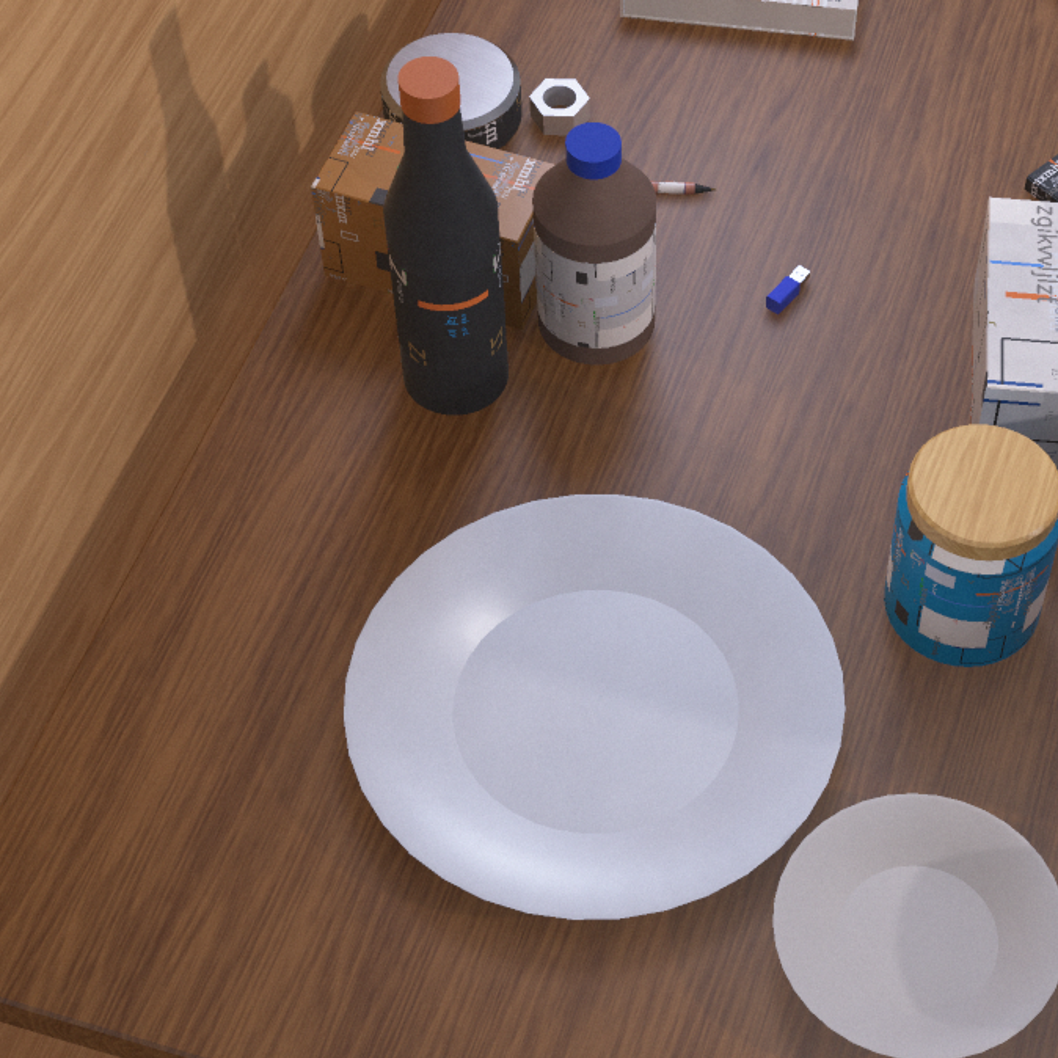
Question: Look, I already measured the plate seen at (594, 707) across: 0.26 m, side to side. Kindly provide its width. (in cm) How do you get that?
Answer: Physical size ≈ 26.0 cm (given)
Answer: 26.0 cm
